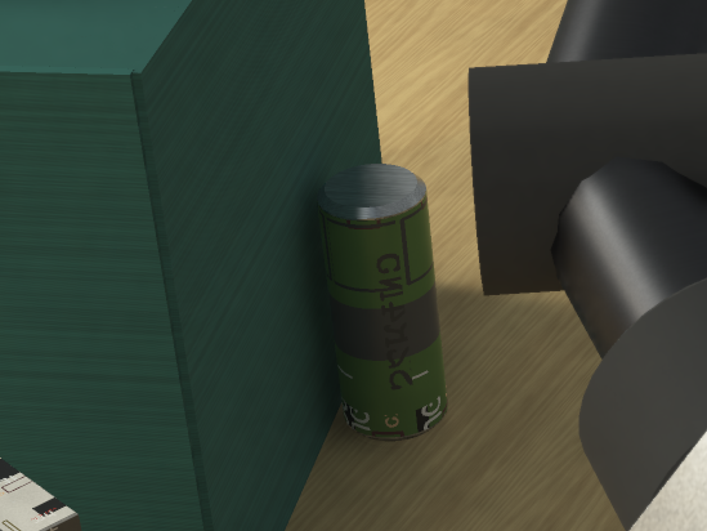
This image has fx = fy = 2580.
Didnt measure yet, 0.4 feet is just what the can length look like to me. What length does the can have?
About 0.5 feet.

